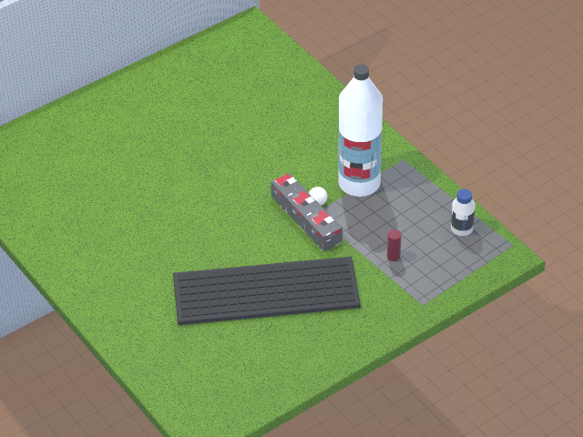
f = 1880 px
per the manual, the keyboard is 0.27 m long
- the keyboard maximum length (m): 0.27
